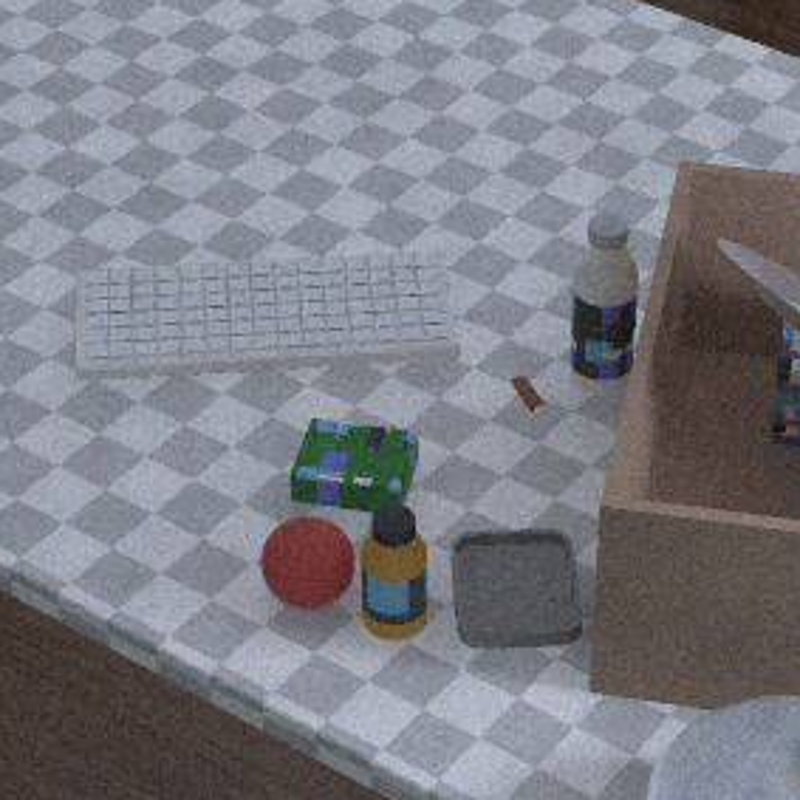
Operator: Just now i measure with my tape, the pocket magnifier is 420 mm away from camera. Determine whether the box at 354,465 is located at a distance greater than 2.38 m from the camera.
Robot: no
